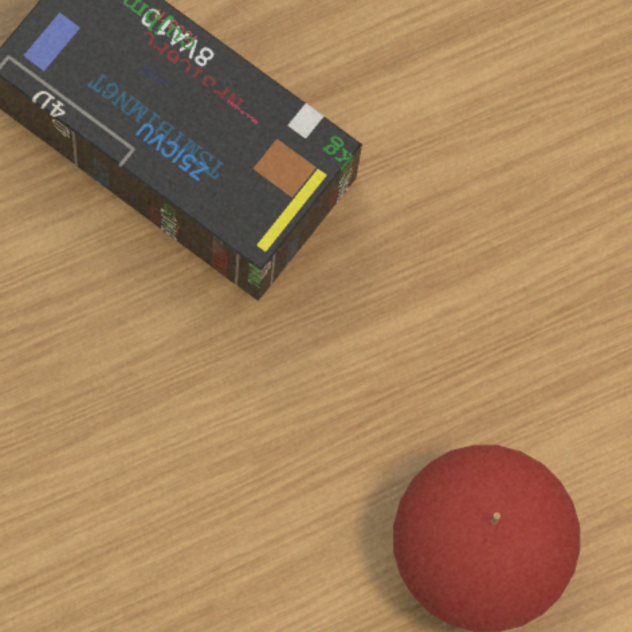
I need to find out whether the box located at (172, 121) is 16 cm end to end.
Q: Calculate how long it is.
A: 14 cm
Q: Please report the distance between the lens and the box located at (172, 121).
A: 126 cm
